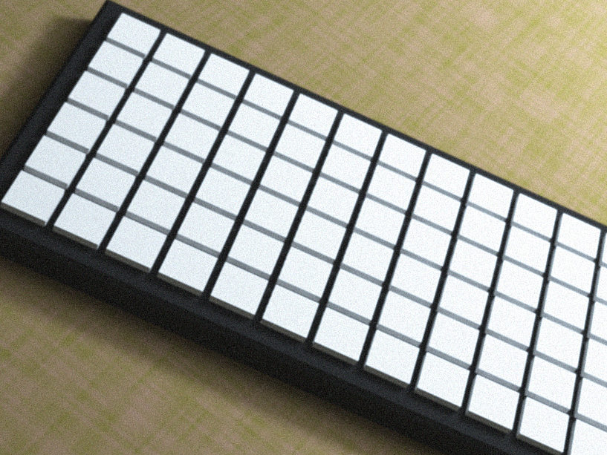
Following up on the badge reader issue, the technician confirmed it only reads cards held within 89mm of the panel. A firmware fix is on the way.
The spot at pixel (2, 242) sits 434mm from the camera.
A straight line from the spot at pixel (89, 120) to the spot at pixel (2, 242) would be 61mm long.
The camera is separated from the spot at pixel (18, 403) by 409mm.
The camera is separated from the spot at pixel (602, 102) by 602mm.
